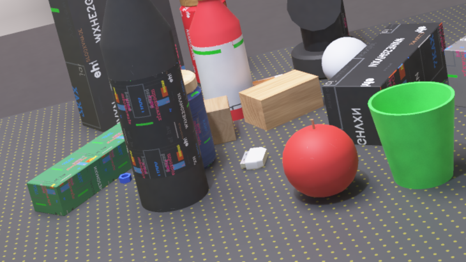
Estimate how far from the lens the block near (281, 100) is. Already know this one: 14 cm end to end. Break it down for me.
Physical size ≈ 14.0 cm (from the question)
Endpoints: (244, 115), (319, 84)
Apparent size = √((319 − 244)² + (115 − 84)²) = 81 px
Focal length ≈ 910 px
Depth = focal length × physical size ÷ apparent size = 910 × 14.0 ÷ 81 = 157.3 cm
